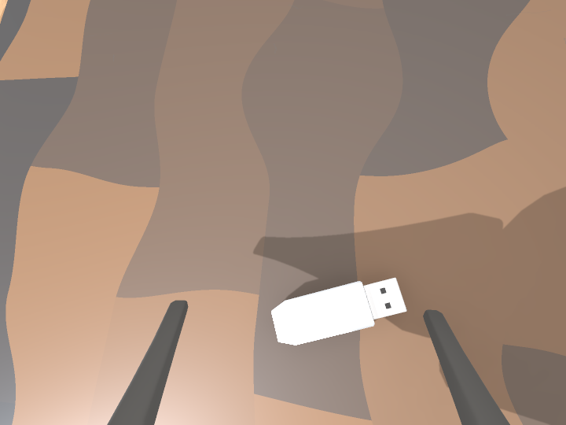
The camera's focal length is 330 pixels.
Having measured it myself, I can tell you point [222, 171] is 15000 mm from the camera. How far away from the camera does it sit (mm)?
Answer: 15000 mm can't be right. It looks like about 146 mm.
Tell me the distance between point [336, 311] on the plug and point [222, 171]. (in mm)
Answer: 76 mm
